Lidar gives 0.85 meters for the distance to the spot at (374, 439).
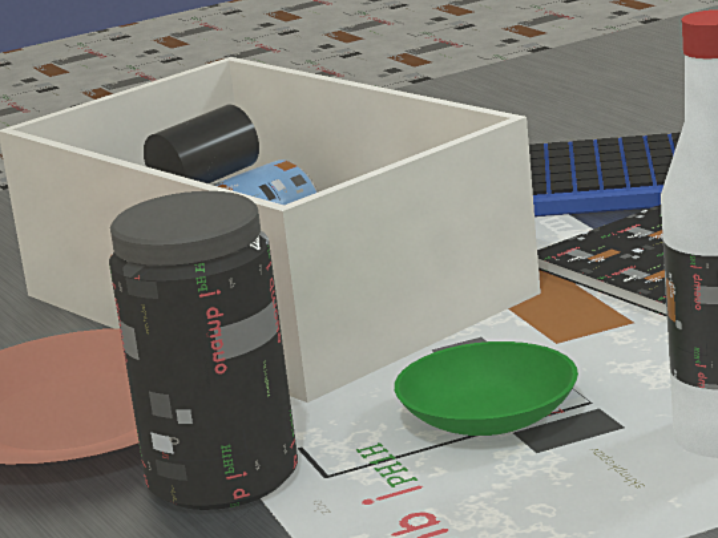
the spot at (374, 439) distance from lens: 0.85 meters.
